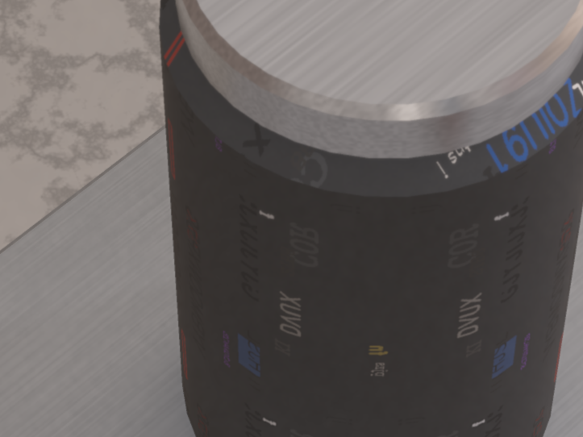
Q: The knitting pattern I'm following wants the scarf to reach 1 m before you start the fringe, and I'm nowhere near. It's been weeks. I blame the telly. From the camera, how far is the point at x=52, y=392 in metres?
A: 0.606 m.
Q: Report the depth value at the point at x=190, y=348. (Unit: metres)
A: 0.562 m.
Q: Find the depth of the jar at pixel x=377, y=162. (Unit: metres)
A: 0.472 m.
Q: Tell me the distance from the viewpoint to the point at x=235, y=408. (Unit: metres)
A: 0.555 m.
